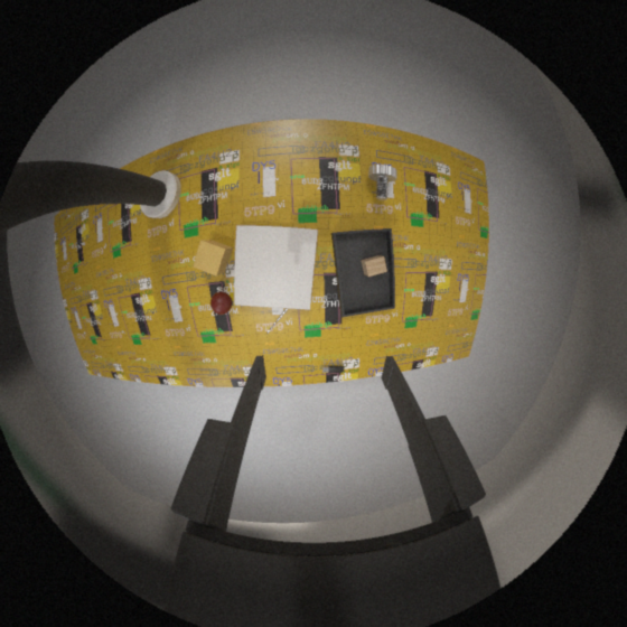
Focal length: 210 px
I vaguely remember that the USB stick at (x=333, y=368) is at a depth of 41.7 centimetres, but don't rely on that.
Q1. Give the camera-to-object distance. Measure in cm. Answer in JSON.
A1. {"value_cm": 41.1}

